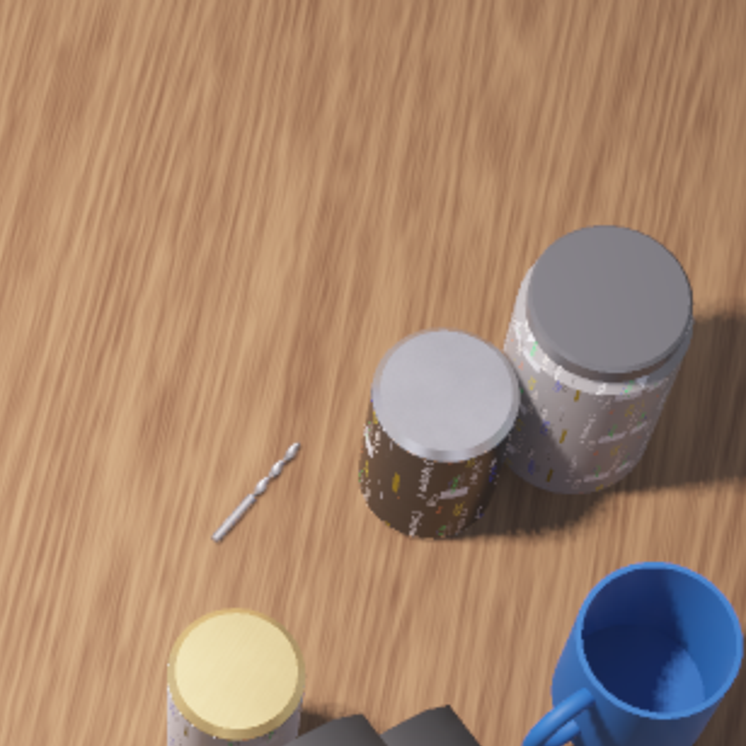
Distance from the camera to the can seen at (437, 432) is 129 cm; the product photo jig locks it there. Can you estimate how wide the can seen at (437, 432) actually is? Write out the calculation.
Depth ~ 129.0 cm, as given
Endpoints: (366, 415), (505, 450)
Apparent size = sqrt((505 - 366)**2 + (450 - 415)**2) = 143 px
Focal length ~ 2600 px
Physical size = depth * apparent size / focal length = 129.0 * 143 / 2600 = 7.1 cm
